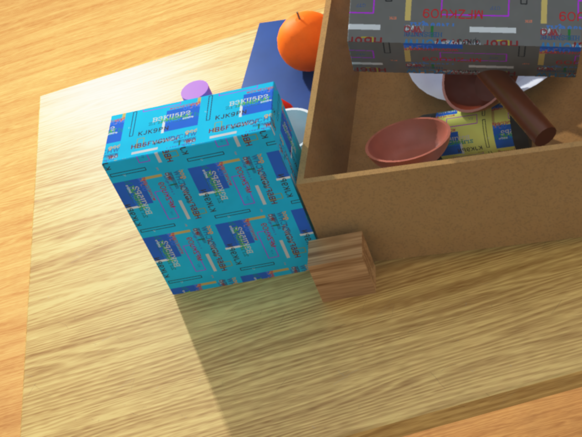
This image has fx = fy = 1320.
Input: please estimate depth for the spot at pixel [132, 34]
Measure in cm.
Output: approximately 289 centimetres
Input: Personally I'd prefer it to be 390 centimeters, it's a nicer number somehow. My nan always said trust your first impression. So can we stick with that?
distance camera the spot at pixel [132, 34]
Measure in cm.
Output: approximately 289 centimetres
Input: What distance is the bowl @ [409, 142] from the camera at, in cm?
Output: approximately 137 centimetres
